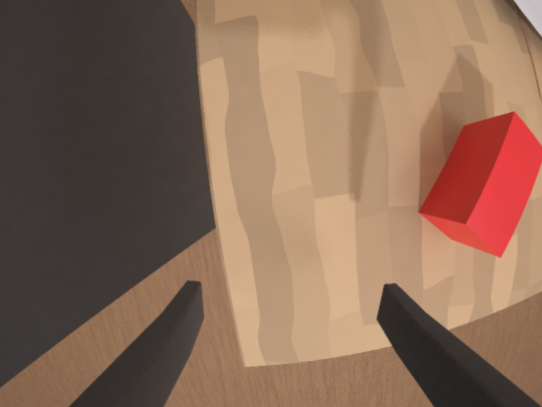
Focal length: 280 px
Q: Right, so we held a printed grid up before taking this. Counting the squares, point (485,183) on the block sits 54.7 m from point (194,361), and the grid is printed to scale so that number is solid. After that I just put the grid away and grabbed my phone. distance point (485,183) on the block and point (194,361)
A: Roughly 54.7 in. The 54.7 m figure must have the wrong number or unit.
